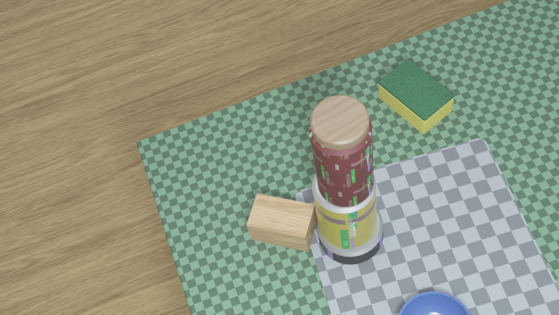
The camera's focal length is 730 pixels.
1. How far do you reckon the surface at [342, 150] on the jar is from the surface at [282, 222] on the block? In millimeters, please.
241 millimetres.
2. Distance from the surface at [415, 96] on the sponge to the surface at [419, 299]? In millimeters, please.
290 millimetres.
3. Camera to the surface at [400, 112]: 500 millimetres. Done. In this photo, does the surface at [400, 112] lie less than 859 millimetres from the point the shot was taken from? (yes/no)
Yes.
